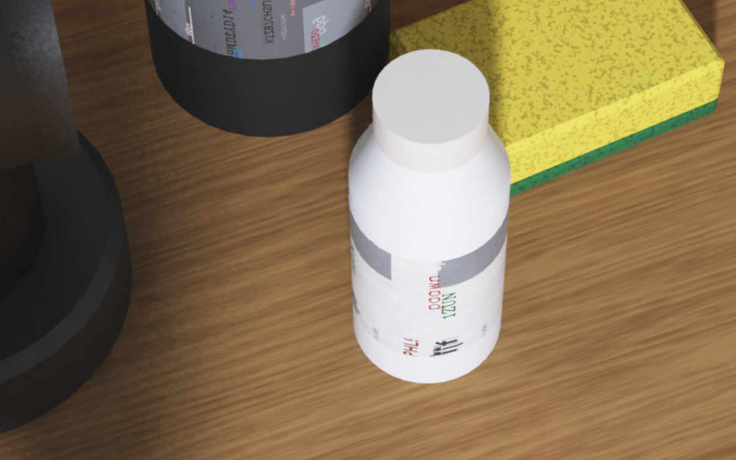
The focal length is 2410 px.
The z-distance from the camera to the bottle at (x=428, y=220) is 631 millimetres.
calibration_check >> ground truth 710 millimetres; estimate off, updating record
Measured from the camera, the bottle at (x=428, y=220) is 710 millimetres away.
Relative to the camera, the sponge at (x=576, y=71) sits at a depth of 818 millimetres.
